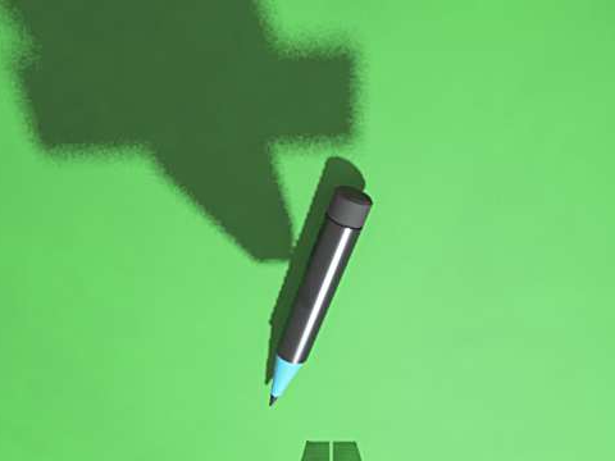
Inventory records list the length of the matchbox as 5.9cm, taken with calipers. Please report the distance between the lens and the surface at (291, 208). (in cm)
Depth: 14.6cm.
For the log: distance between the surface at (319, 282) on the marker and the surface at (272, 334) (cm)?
My estimate is 4cm.
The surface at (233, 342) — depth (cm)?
17.1cm from the camera.
